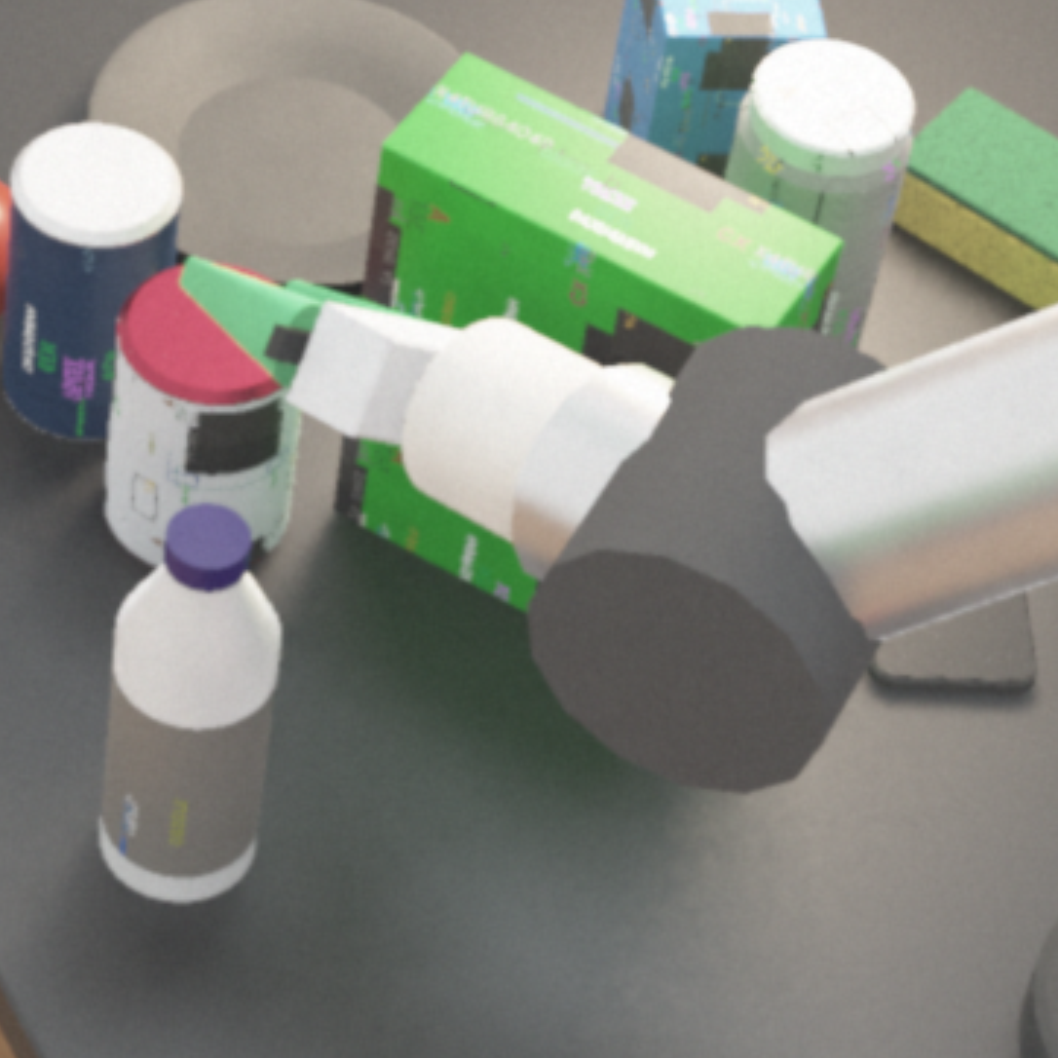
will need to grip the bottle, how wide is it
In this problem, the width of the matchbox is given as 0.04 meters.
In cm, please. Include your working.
Distance: about 155.8 cm
Edges: (113, 695), (270, 708)
Size in pixels = sqrt((270 - 113)^2 + (708 - 695)^2) = 158 px
Focal length: about 4360 px
True size = distance * size in pixels / focal length = 155.8 * 158 / 4360 = 5.6 cm
